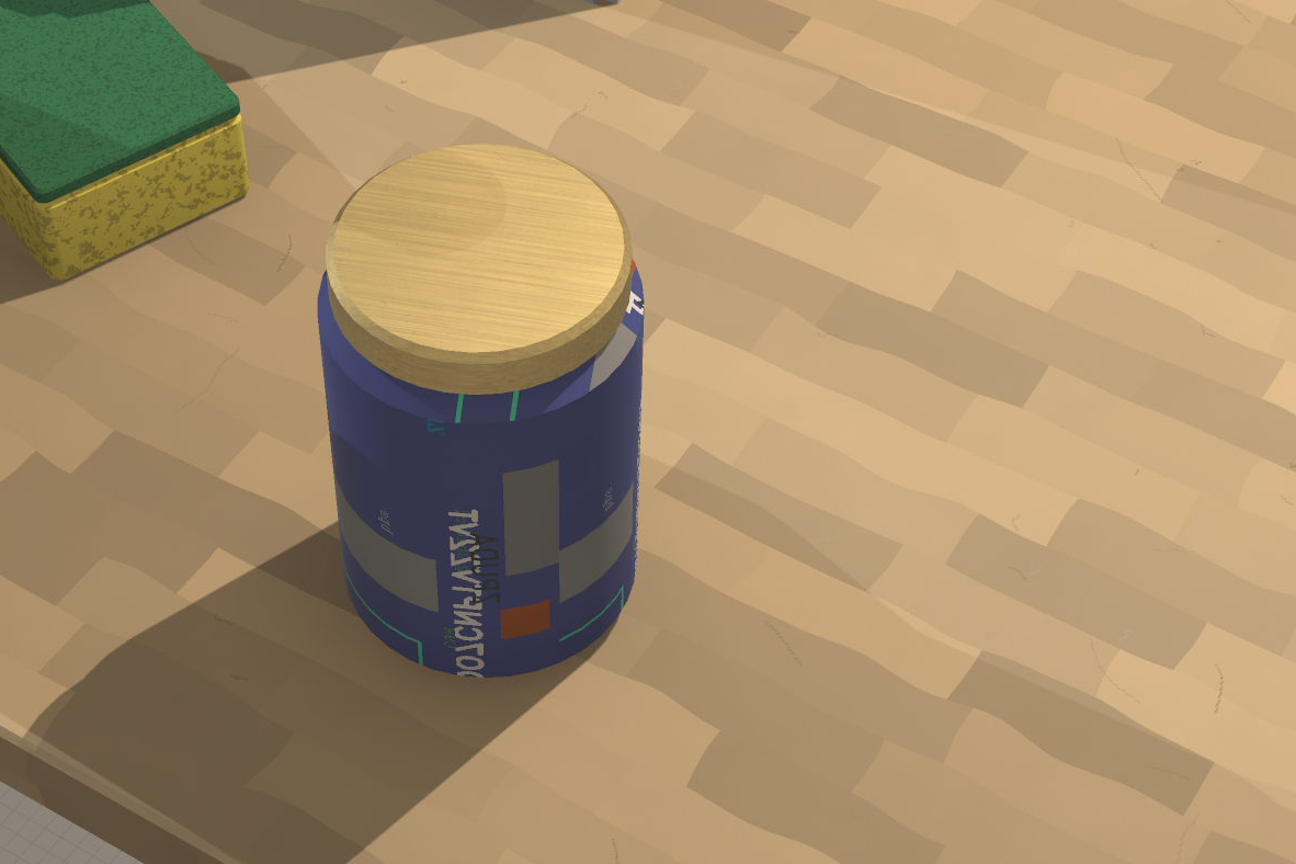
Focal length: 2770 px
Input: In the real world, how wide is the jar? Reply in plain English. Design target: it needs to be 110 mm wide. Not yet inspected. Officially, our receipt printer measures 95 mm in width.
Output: About 80 mm across.
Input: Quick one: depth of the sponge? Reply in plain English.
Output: The sponge sits about 849 mm away.
